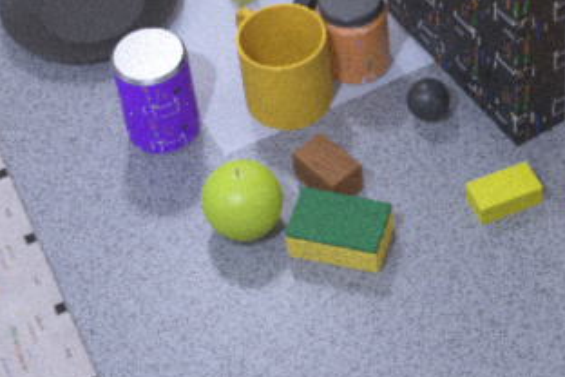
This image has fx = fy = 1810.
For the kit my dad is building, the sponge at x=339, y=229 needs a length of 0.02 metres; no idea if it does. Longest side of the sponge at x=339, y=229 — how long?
around 0.09 metres
